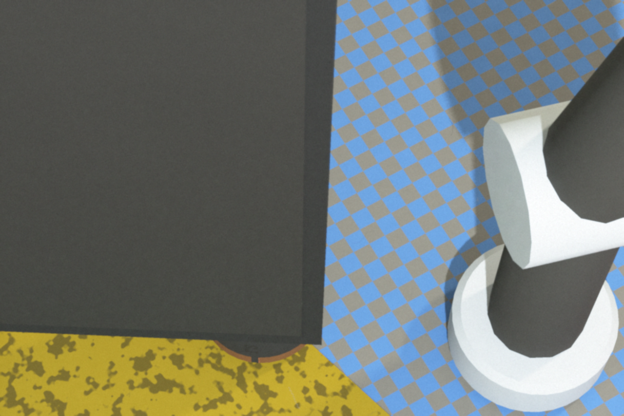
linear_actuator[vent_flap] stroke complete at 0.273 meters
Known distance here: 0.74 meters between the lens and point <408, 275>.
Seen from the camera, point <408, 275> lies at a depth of 0.74 meters.
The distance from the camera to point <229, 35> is 0.419 meters.
